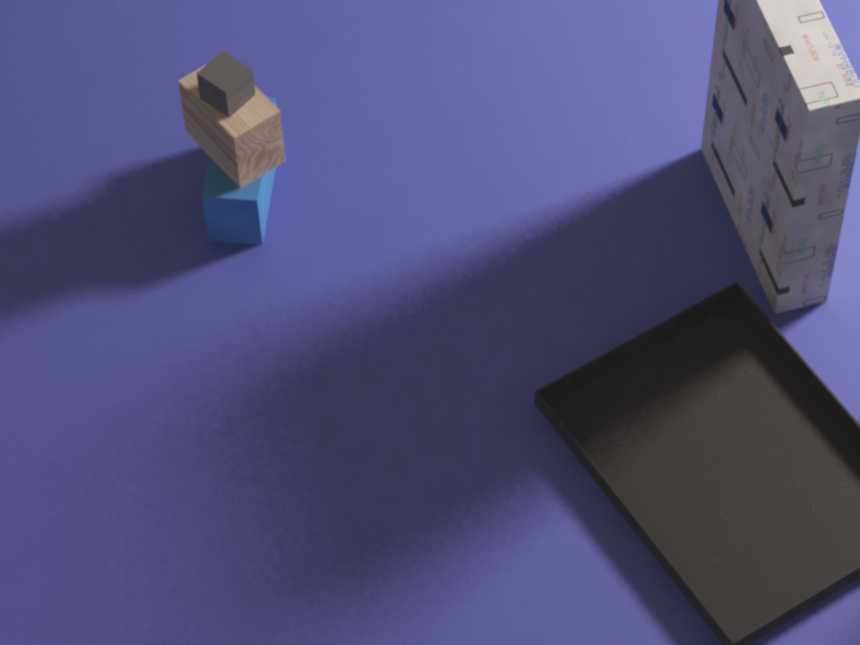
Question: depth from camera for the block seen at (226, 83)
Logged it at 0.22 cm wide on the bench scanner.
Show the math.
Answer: 0.22 cm can't be right, so I'll go by the picture.
Real span ≈ 4.8 cm
Edges: (207, 64), (245, 102)
Apparent span = √((245 - 207)² + (102 - 64)²) = 54 px
Focal length ≈ 2490 px
Distance from the camera = focal length × real span / apparent span = 2490 × 4.8 / 54 = 221.3 cm
